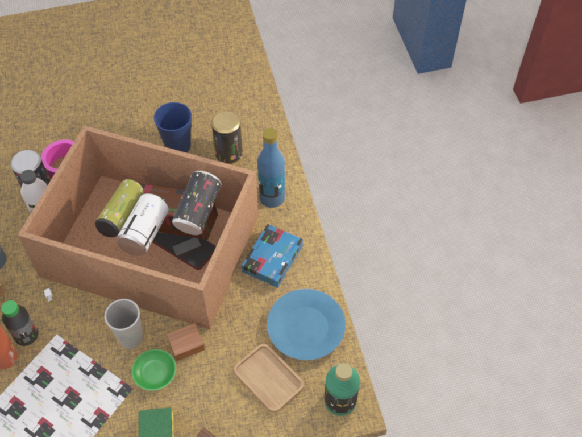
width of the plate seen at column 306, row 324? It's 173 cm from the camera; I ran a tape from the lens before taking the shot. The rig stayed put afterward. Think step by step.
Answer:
Depth: about 173.0 cm (your figure)
Endpoints: (267, 324), (345, 324)
Size in the image = 345 - 267 = 78 px
Focal length: about 830 px
True size = depth * size in the image / focal length = 173.0 * 78 / 830 = 16.3 cm
